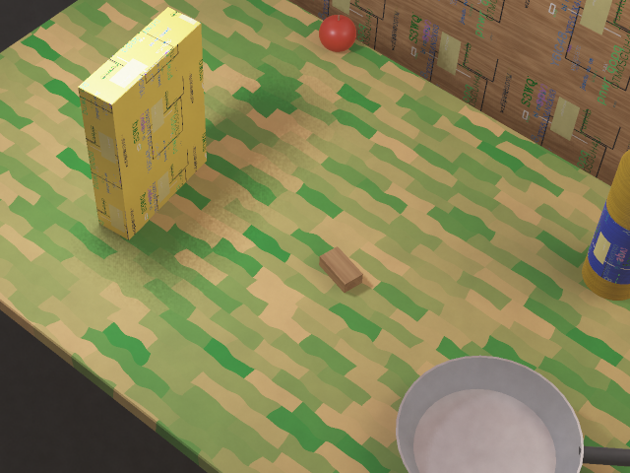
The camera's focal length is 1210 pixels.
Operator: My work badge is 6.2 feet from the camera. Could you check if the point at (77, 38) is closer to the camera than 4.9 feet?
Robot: no
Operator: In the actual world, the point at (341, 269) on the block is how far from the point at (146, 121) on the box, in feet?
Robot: 1.1
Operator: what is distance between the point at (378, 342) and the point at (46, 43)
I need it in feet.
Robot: 2.6
